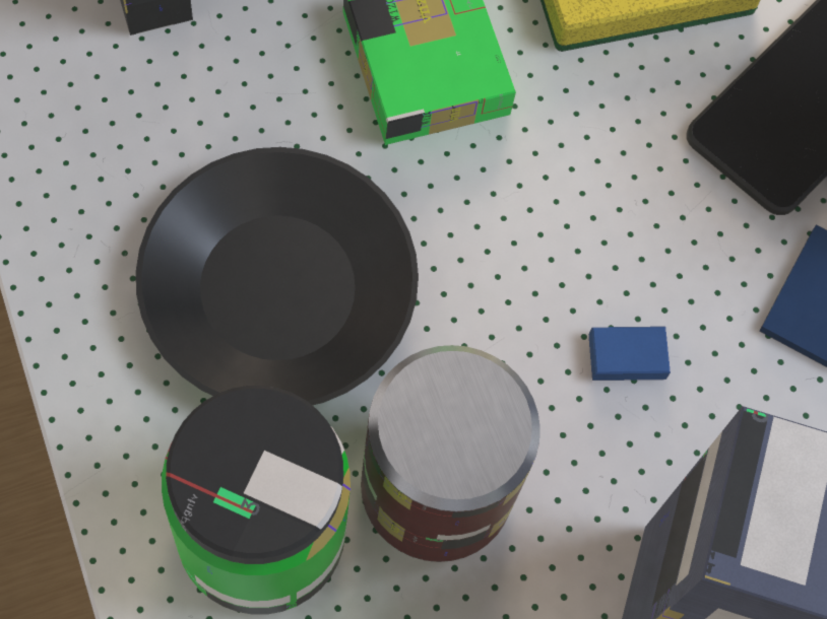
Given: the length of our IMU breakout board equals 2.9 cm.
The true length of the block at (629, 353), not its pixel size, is 3.8 cm.
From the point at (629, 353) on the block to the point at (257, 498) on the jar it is 23.1 cm.
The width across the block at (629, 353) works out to 2.7 cm.
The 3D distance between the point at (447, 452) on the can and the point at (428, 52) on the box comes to 25.3 cm.
